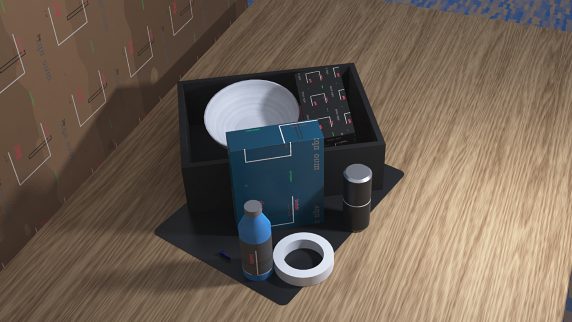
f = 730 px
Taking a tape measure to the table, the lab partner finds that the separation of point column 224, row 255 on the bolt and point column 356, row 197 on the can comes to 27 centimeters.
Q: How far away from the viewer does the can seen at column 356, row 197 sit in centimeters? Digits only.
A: 135
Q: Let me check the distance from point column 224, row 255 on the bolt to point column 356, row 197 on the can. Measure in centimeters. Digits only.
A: 27
